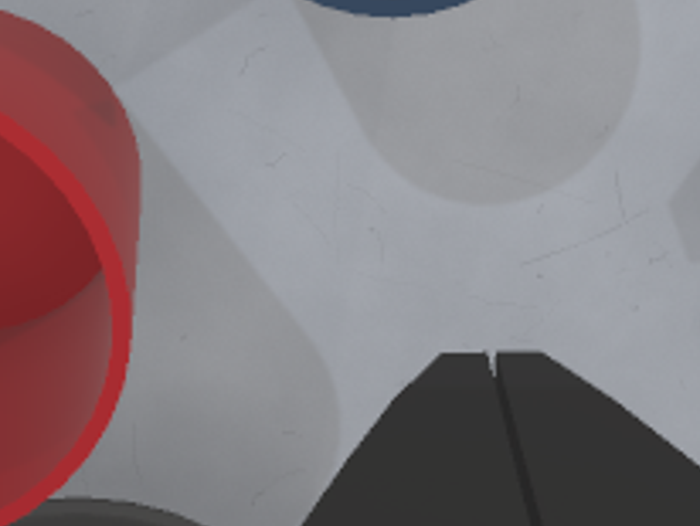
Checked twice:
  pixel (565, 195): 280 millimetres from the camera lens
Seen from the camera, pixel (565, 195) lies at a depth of 280 millimetres.
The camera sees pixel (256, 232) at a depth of 271 millimetres.
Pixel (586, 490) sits 79 millimetres from the camera.
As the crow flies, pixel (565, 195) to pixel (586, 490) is 207 millimetres.
